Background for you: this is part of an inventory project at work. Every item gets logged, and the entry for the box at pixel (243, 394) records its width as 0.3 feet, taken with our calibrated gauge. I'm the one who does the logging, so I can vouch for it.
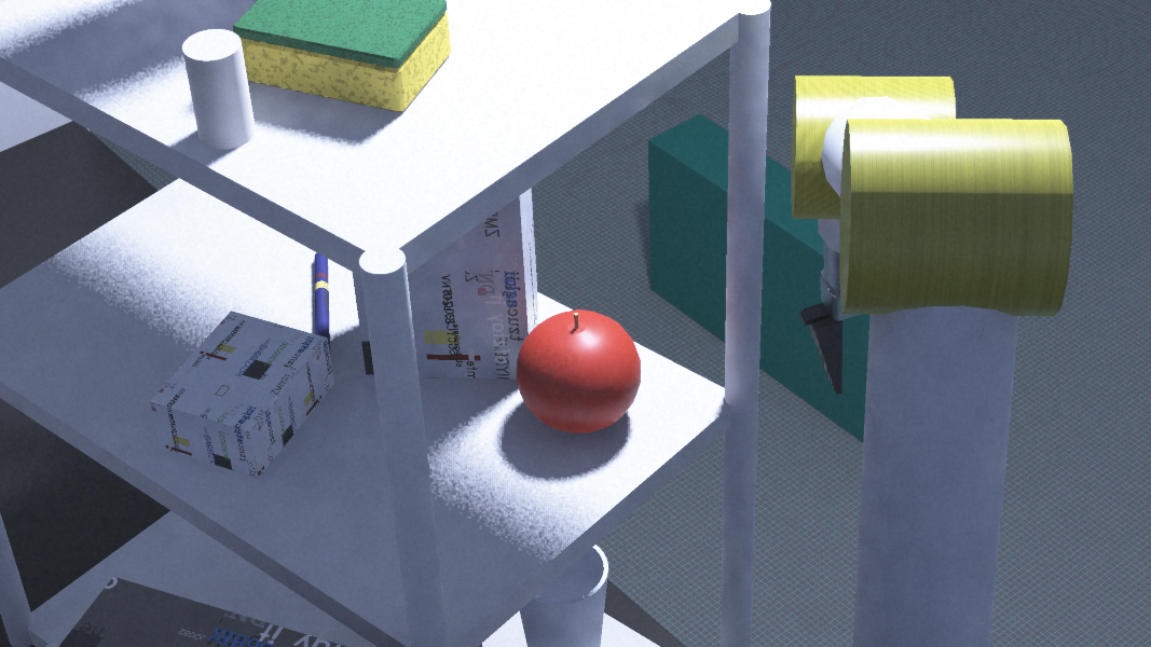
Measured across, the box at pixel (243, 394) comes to 0.3 feet.
